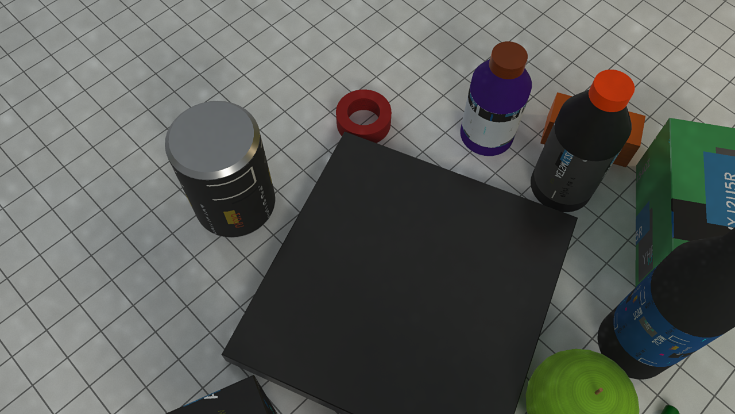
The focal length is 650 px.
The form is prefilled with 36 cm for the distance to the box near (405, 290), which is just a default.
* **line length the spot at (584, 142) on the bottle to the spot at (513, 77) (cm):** 8.3
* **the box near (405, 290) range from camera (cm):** 54.4
